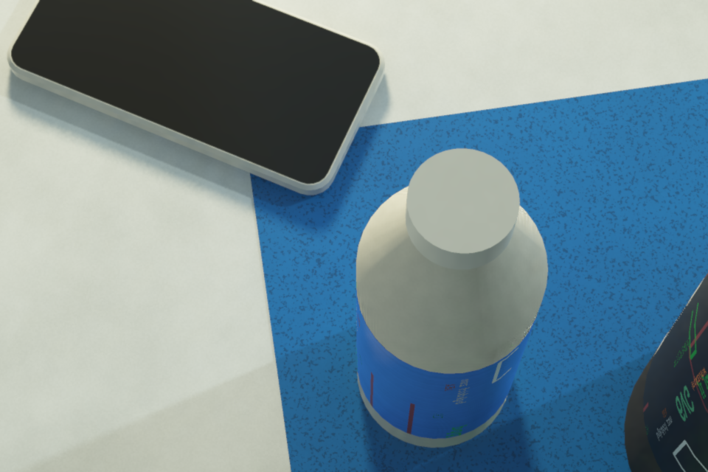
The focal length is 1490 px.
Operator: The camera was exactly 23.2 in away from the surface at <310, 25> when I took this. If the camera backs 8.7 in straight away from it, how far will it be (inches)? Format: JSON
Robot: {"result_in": 31.9}
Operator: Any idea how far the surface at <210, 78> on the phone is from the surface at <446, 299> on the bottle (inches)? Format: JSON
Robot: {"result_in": 8.1}
